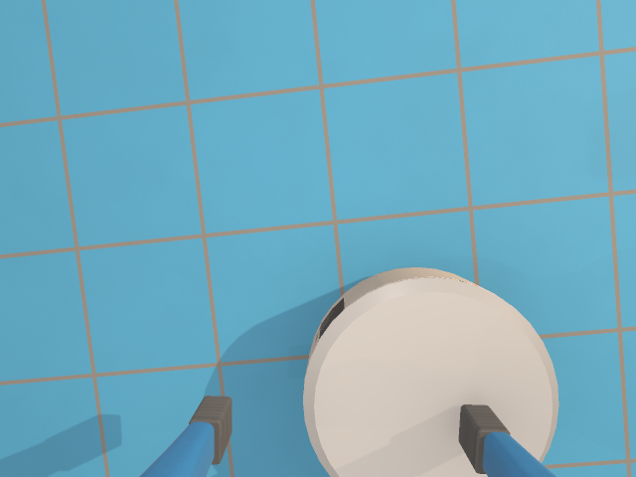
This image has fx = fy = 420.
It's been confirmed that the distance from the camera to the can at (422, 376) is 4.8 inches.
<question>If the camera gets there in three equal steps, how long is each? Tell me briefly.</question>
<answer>It works out to 1.6 inches.</answer>
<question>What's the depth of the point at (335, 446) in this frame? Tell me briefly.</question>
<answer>The point at (335, 446) sits 4.9 inches from the camera.</answer>
